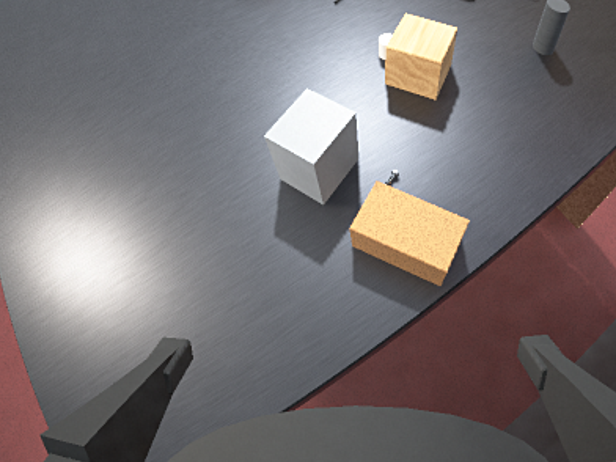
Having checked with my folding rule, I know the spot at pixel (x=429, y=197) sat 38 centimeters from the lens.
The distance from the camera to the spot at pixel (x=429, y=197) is 38 centimeters.
